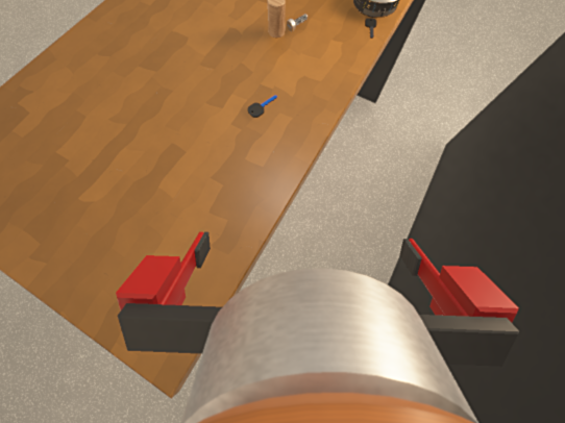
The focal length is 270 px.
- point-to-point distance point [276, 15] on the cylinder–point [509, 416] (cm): 64.2
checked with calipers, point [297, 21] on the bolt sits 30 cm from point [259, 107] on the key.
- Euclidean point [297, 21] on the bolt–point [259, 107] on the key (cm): 30
